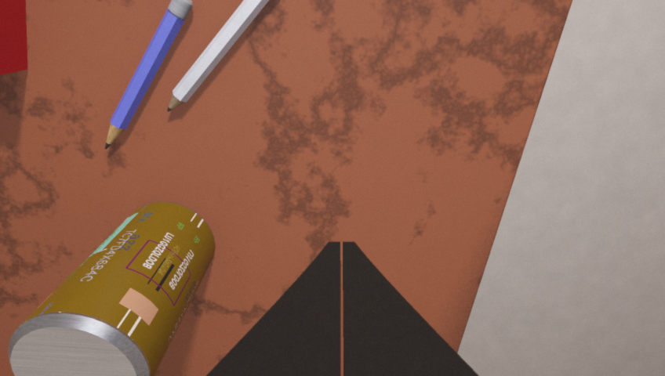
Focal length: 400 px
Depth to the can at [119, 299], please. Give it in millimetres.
About 194 millimetres.
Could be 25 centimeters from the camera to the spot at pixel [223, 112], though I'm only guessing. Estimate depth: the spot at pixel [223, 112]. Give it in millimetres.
Roughly 260 millimetres from the viewpoint.
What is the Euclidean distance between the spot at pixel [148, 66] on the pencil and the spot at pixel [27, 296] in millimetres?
Estimated: 226 millimetres.
